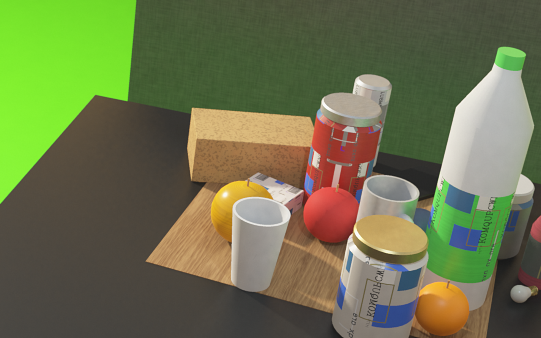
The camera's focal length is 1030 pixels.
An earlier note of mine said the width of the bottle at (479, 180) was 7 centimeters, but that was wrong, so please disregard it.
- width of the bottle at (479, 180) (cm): 9
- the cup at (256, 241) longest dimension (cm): 11
